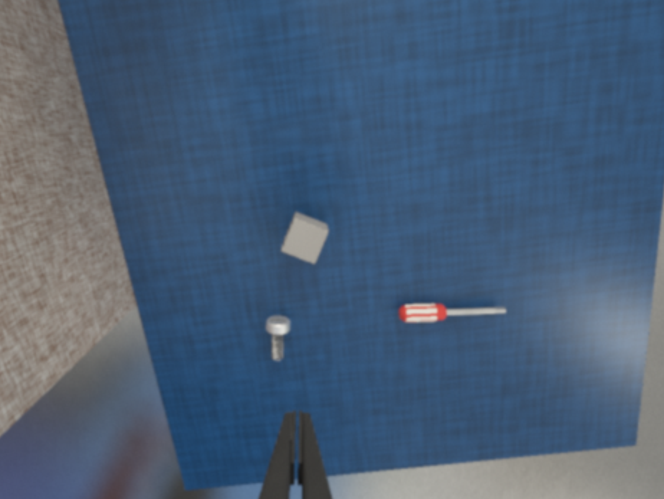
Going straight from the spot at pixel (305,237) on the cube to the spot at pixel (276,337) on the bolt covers 0.106 m.
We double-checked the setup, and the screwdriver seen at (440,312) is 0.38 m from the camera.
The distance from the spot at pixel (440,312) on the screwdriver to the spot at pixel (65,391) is 1.401 m.
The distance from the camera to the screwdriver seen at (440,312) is 0.38 m.
